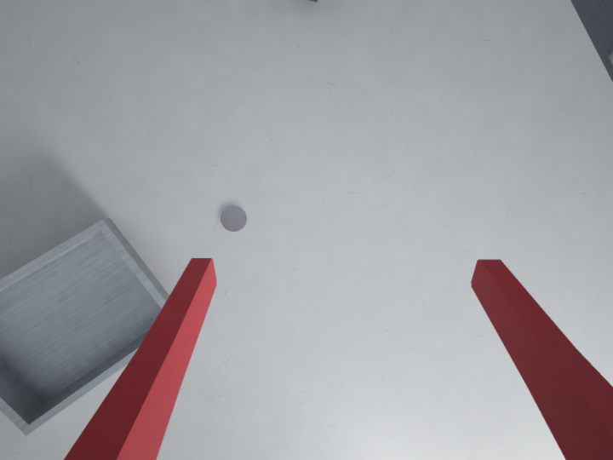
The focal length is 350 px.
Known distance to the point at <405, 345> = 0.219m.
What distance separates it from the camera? 0.219m
